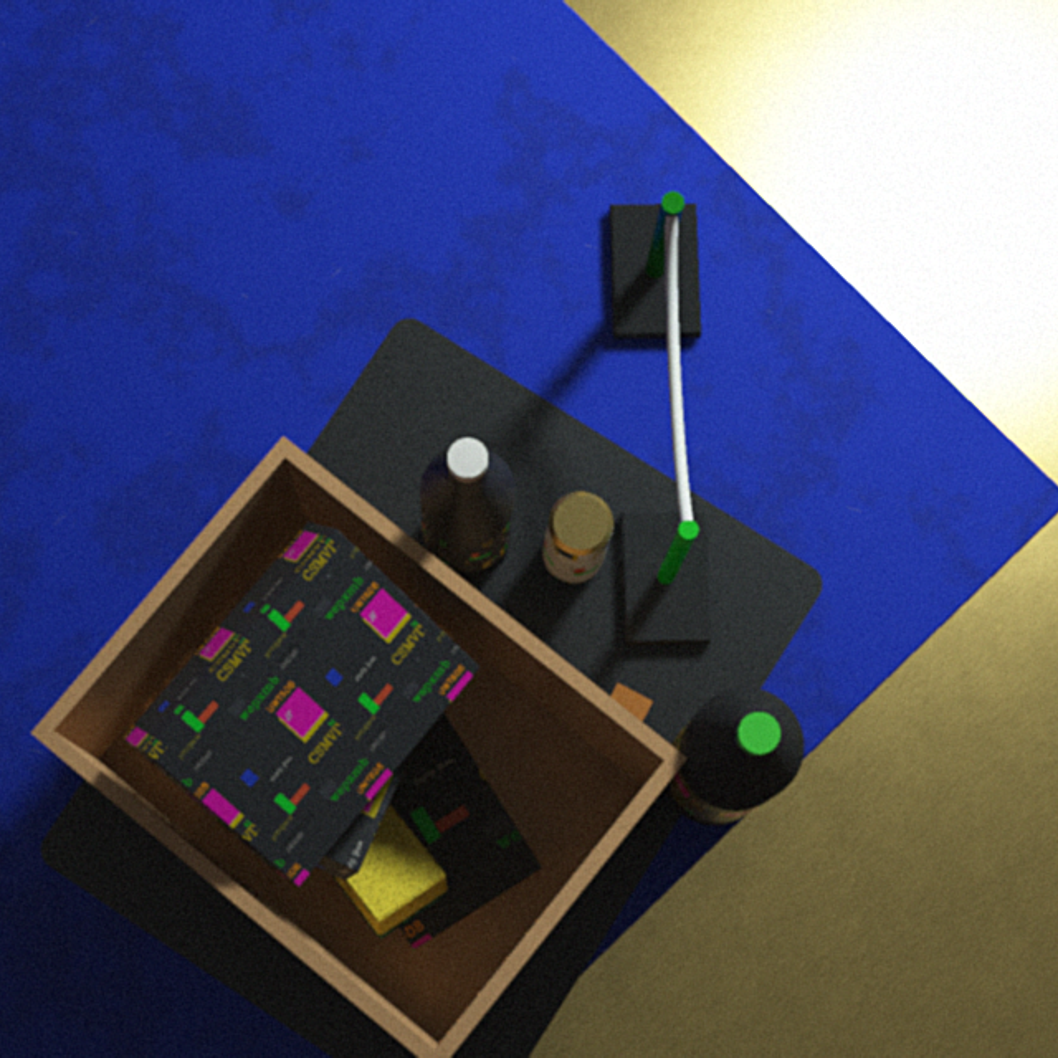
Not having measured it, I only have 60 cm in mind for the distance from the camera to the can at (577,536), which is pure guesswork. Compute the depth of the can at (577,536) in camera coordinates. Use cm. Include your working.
Actual size ≈ 5.0 cm
Edge pixels: (547, 527), (605, 546)
Apparent size = sqrt((605 - 547)^2 + (546 - 527)^2) = 61 px
Focal length ≈ 2290 px
Depth = focal length * actual size / apparent size = 2290 * 5.0 / 61 = 187.7 cm
